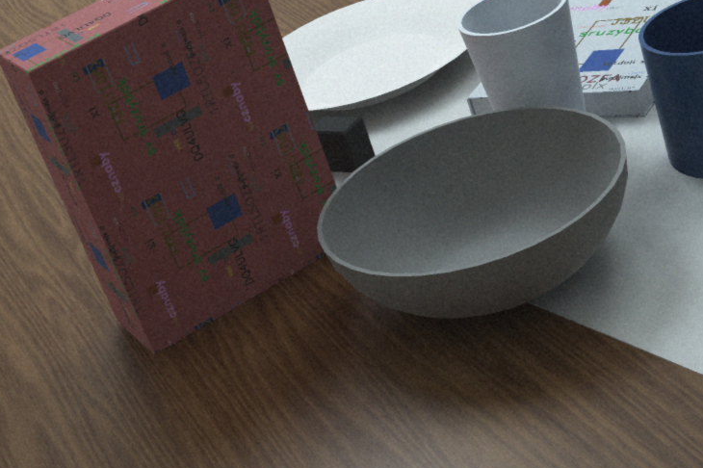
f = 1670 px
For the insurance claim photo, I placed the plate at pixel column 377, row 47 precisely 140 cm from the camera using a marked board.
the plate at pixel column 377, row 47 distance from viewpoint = 140 cm
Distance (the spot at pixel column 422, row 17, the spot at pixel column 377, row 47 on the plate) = 4.7 cm
